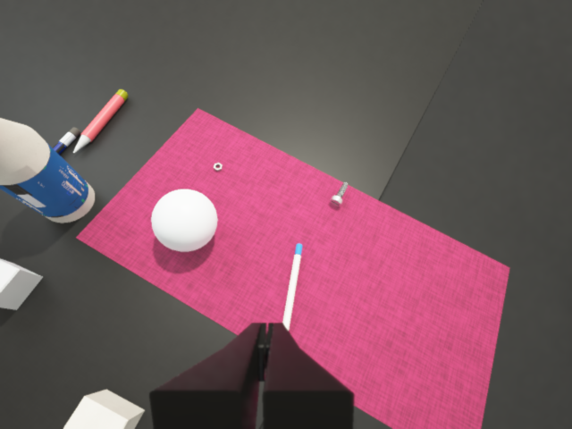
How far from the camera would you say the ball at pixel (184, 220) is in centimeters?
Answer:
28
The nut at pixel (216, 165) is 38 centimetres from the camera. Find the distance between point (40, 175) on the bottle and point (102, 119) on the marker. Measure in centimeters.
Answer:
15
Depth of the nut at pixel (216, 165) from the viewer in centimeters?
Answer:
38
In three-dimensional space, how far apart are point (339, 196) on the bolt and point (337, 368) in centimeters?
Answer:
20
